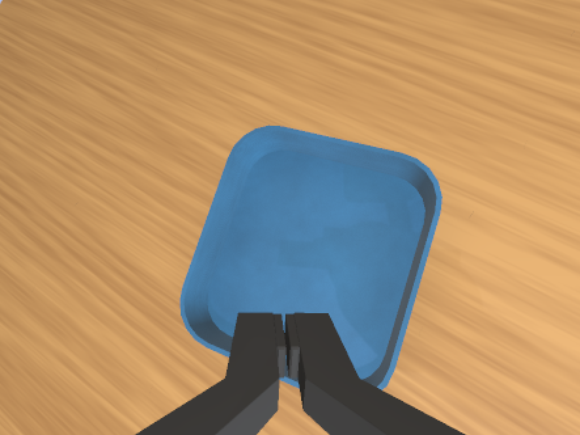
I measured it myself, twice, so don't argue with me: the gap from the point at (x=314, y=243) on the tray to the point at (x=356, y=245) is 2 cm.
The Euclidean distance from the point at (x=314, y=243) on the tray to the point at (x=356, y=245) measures 2 cm.
